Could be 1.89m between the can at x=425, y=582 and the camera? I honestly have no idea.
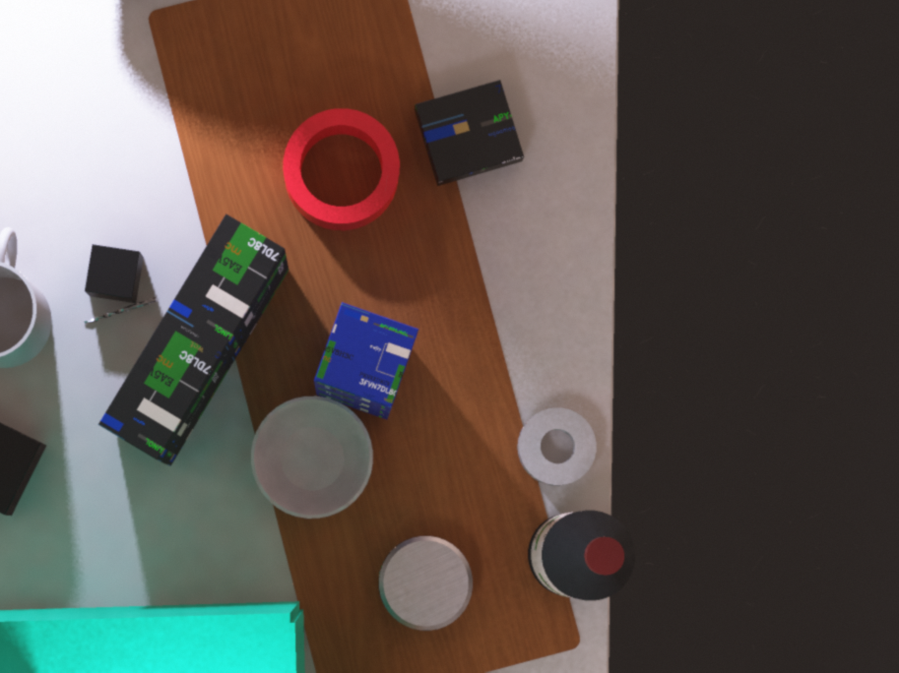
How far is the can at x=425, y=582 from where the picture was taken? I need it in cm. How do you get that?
Real size ≈ 8.5 cm
Endpoints: (378, 583), (472, 583)
Size in pixels = 472 - 378 = 94 px
Focal length ≈ 2330 px
Distance from the camera = focal length × real size / size in pixels = 2330 × 8.5 / 94 = 210.7 cm
